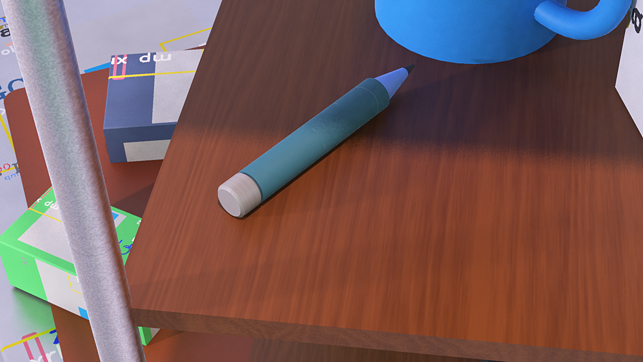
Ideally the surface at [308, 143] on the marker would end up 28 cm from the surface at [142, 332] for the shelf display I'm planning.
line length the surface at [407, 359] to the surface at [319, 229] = 22.7 cm
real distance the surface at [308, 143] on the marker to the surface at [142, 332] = 24.7 cm
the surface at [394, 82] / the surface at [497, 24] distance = 4.4 cm
